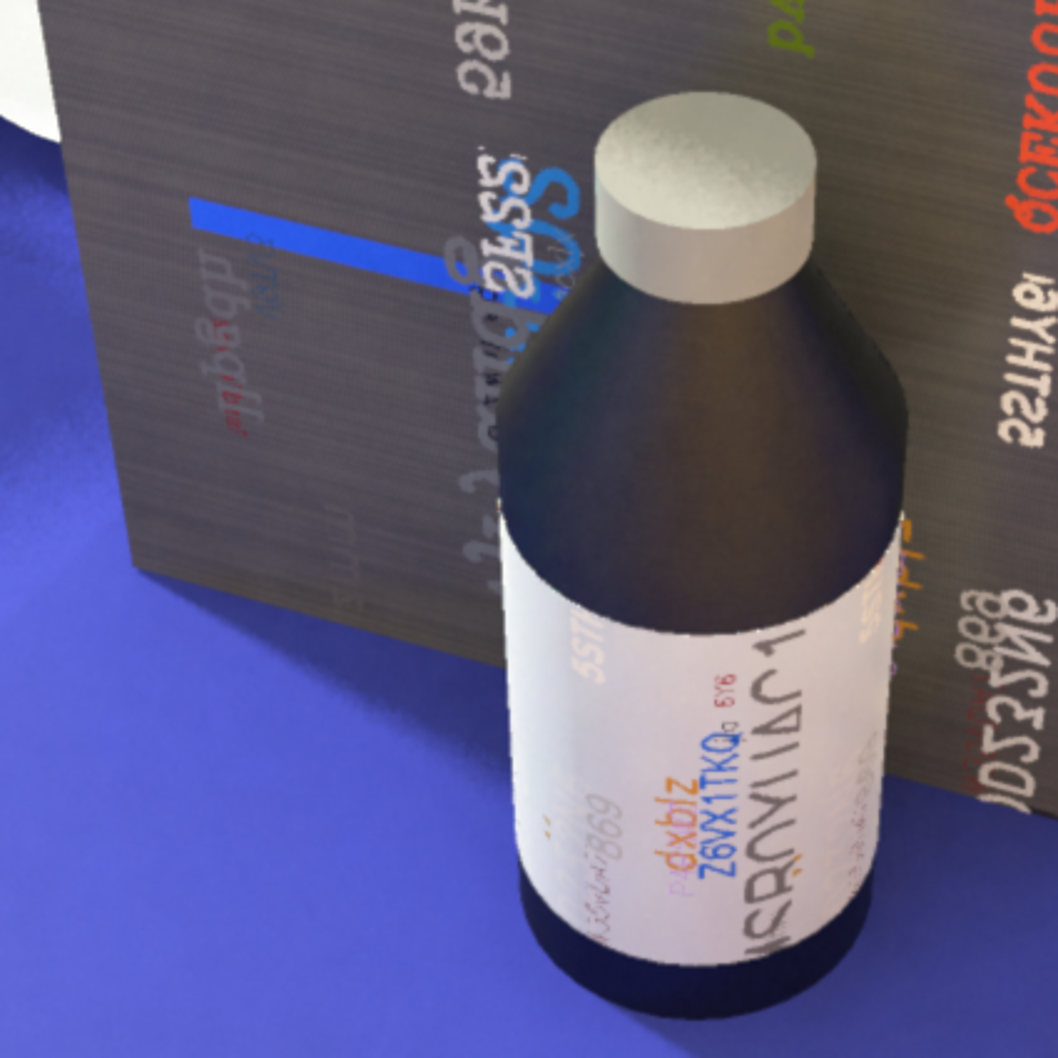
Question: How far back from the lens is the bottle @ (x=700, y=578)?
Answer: 426 mm.

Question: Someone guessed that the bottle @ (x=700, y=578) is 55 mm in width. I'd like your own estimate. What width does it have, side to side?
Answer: 58 mm.

